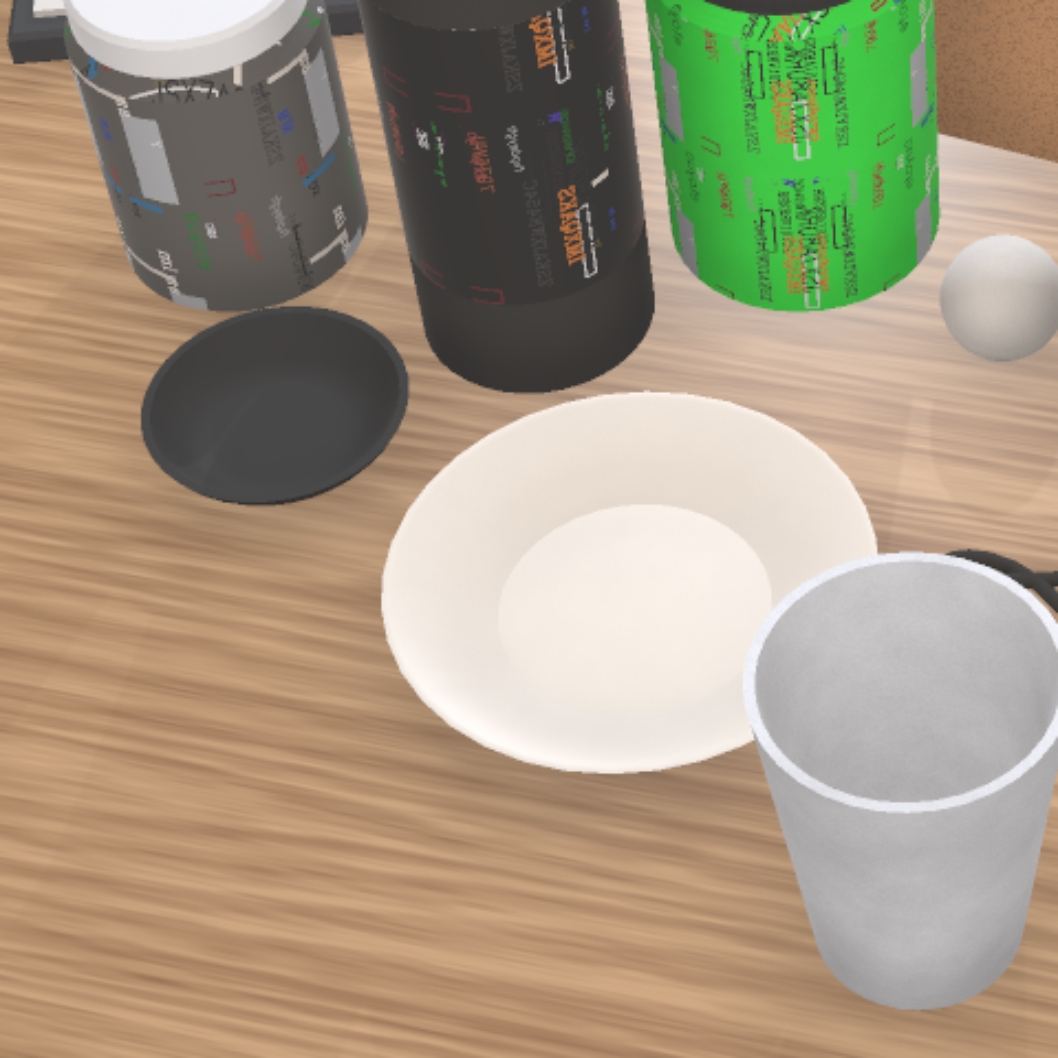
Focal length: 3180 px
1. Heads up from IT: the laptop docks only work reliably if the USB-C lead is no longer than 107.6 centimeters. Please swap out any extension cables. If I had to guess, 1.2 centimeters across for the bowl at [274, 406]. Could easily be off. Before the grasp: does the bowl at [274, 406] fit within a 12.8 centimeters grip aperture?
yes
